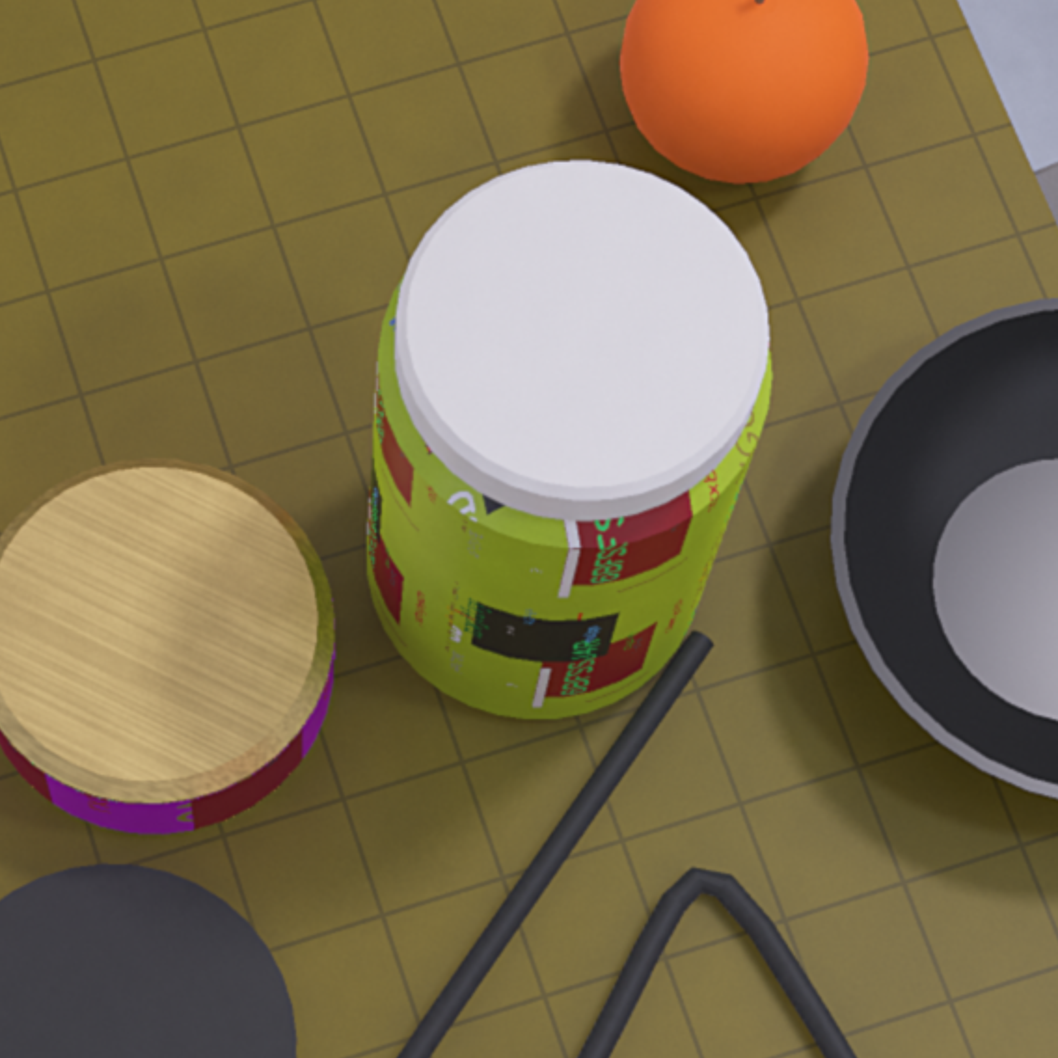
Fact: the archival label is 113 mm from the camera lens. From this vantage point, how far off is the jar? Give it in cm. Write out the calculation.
Actual size: about 7.7 cm
Opposite edges: (375, 429), (752, 451)
Size in pixels = sqrt((752 - 375)^2 + (451 - 429)^2) = 378 px
Focal length: about 3030 px
Depth = focal length * actual size / size in pixels = 3030 * 7.7 / 378 = 61.7 cm
